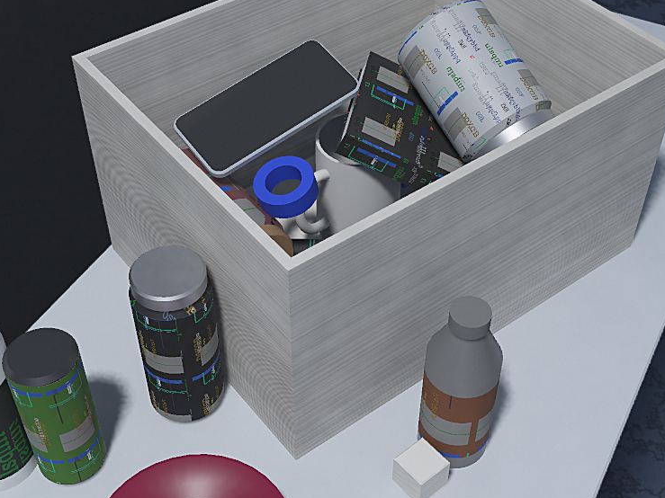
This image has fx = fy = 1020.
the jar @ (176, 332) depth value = 75.6 centimeters.
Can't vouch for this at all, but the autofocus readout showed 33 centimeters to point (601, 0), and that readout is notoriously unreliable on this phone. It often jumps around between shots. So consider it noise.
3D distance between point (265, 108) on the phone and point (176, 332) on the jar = 23.6 centimeters.
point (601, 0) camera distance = 294 centimeters.
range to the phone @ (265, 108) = 89.2 centimeters.
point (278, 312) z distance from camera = 70.6 centimeters.
